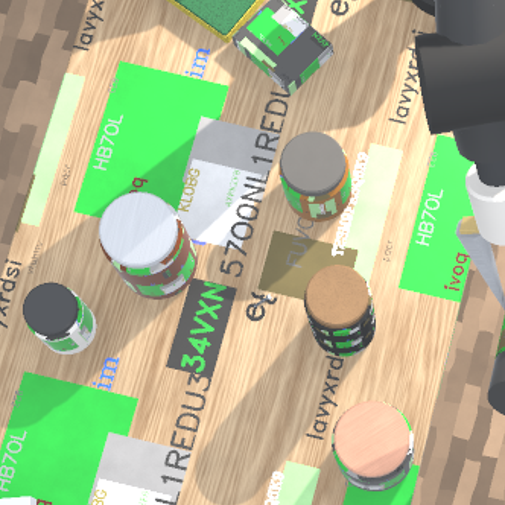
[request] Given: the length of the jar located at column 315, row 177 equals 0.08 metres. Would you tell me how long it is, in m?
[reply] The overall length of the jar located at column 315, row 177 works out to 0.08 metres.
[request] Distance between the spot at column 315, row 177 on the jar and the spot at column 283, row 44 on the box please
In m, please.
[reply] The direct distance between the spot at column 315, row 177 on the jar and the spot at column 283, row 44 on the box works out to 0.16 metres.
